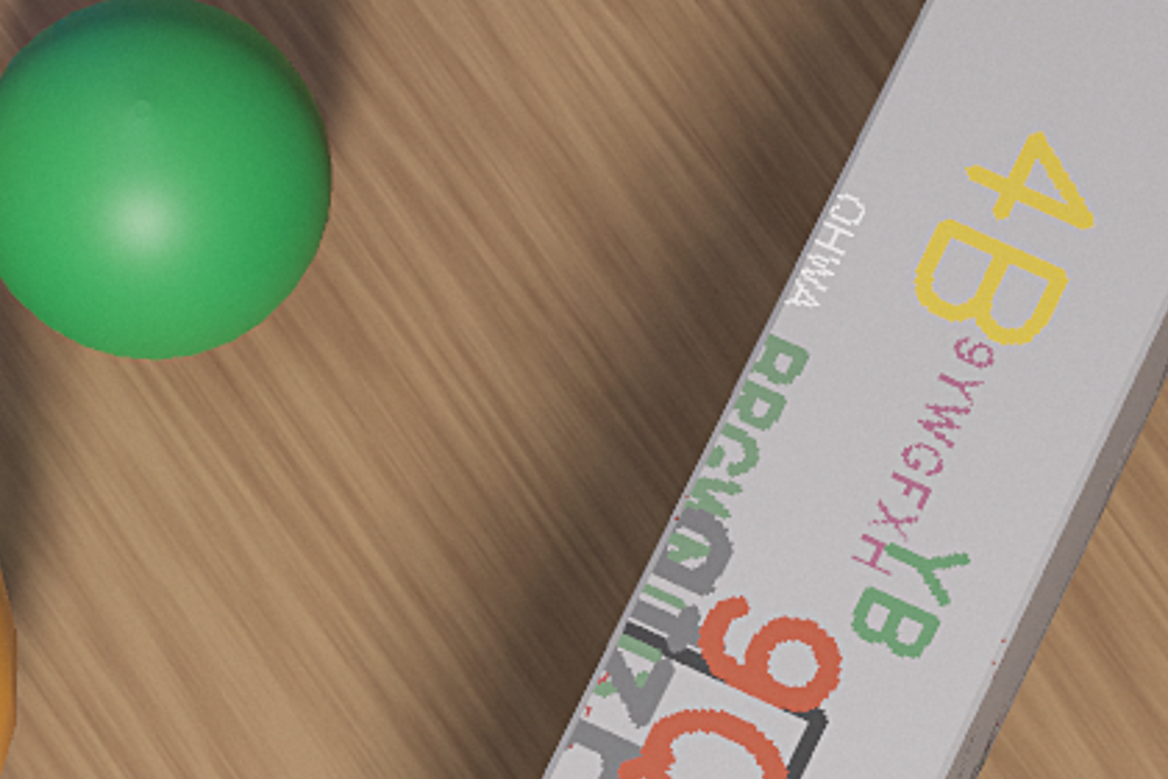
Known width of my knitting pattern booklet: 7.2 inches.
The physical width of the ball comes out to 1.6 inches.
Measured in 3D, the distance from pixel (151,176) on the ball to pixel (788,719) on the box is 4.6 inches.
